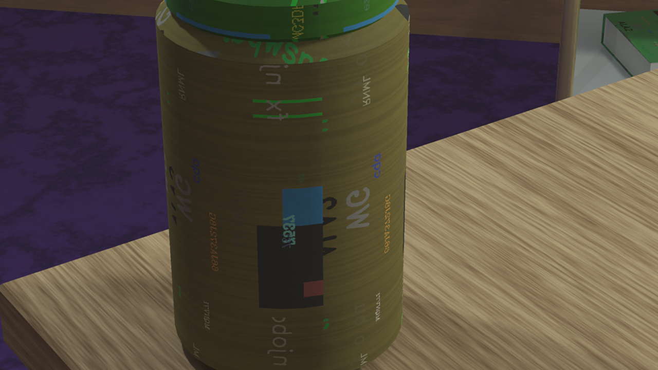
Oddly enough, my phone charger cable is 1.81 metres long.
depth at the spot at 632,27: 1.63 metres
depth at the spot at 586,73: 1.611 metres
